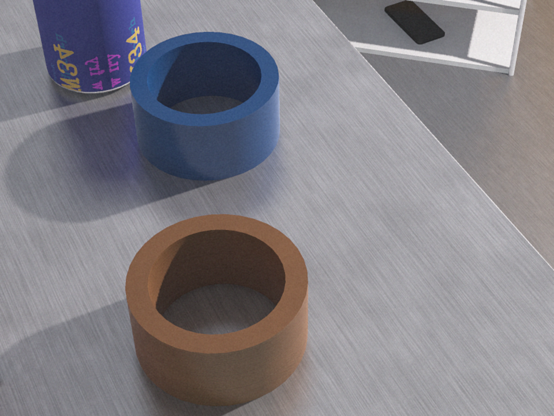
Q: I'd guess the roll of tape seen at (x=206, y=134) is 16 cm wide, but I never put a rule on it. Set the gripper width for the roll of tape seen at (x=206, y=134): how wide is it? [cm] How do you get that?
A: Depth ≈ 72.6 cm
Edge pixels: (132, 107), (278, 105)
Span in pixels = √((278 − 132)² + (107 − 105)²) = 146 px
Focal length ≈ 1100 px
Physical span = depth × span in pixels / focal length = 72.6 × 146 / 1100 = 9.6 cm
